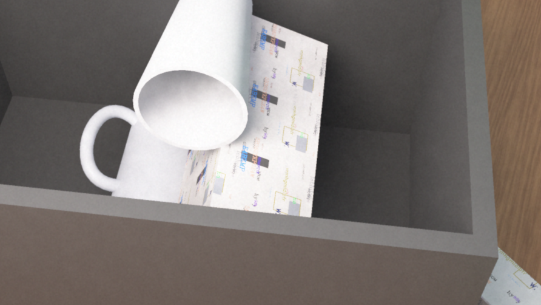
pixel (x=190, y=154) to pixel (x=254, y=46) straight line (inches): 3.8
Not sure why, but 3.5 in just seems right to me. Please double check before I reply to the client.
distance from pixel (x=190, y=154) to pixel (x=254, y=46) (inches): 3.8
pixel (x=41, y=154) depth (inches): 27.3
